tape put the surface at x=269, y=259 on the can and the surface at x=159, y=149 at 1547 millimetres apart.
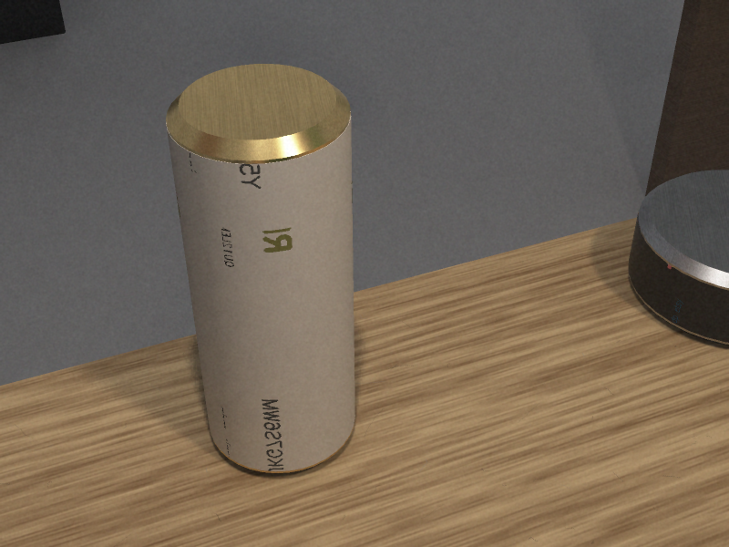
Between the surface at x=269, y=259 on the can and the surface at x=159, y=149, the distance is 1547 millimetres.
